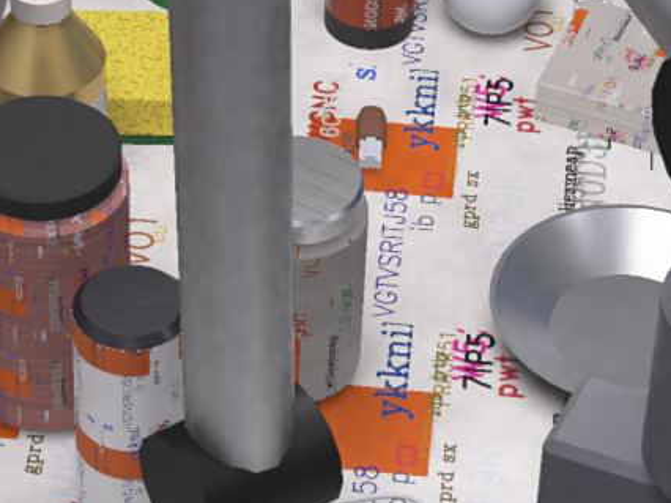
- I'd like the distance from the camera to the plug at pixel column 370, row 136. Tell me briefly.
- The depth is 1.6 meters.
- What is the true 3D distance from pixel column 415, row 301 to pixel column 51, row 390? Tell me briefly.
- Approximately 0.2 meters.
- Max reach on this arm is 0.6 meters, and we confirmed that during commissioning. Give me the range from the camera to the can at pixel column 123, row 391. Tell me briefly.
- 1.4 meters from the camera.
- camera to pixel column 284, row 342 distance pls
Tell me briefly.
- Roughly 1.3 meters from the viewpoint.
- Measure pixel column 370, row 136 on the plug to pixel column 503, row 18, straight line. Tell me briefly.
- My estimate is 0.1 meters.
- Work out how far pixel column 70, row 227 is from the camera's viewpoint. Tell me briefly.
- About 1.4 meters from the camera.
